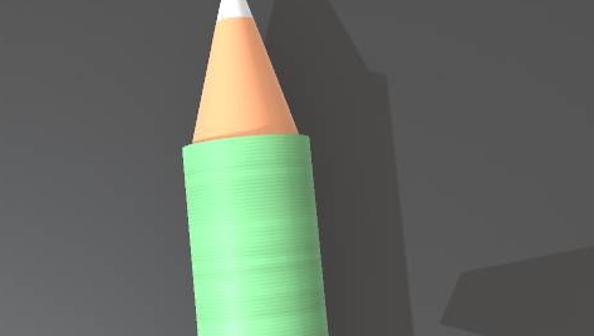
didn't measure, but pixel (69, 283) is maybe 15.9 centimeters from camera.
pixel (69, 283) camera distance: 13.8 centimeters
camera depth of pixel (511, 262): 13.1 centimeters
